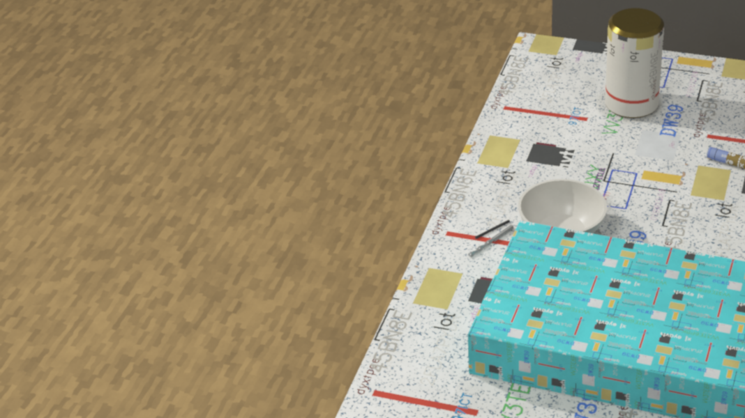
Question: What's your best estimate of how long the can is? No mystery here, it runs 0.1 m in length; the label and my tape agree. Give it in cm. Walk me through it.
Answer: Real size = 10.0 cm (as stated)
So the length is 10.0 cm.
